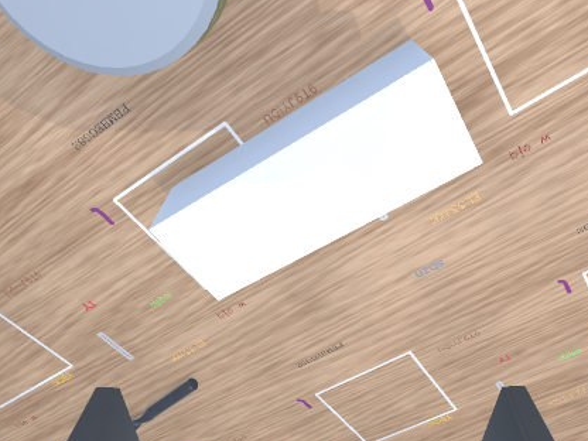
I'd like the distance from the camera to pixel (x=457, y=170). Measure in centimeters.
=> Roughly 18 centimeters.
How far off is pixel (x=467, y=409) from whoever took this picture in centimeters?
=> Roughly 32.3 centimeters.
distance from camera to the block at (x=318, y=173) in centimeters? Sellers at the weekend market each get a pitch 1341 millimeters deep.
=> Roughly 18.2 centimeters.
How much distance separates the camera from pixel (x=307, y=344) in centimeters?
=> Roughly 29 centimeters.
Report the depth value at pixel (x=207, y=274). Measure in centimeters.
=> Roughly 21.1 centimeters.
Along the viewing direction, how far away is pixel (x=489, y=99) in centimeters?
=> Roughly 20.4 centimeters.
